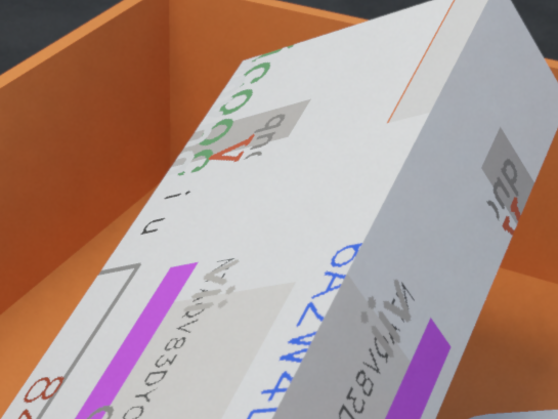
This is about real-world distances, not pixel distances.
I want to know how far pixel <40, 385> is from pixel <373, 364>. 81 millimeters.
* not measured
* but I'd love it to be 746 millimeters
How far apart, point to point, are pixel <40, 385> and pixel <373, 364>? 81 millimeters.
